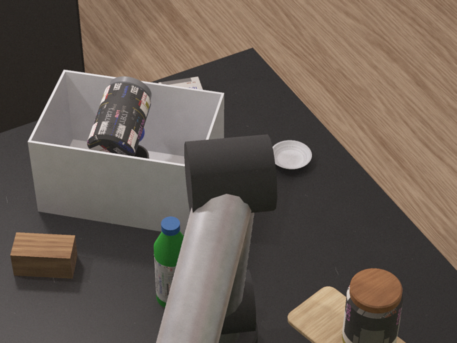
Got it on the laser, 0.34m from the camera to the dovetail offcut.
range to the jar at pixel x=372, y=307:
1.6m
